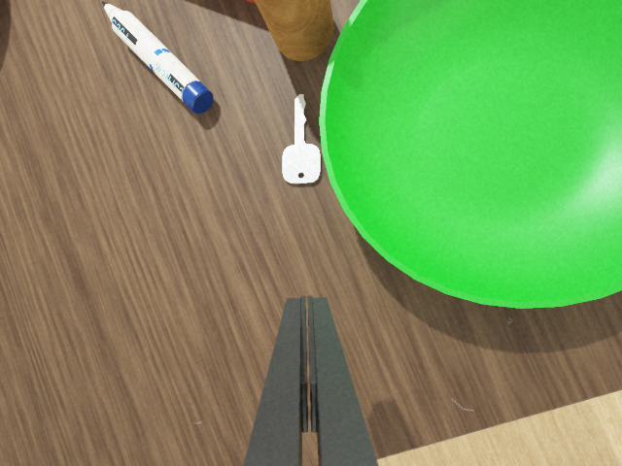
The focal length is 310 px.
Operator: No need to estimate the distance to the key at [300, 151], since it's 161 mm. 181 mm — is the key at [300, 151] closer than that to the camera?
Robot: Yes.
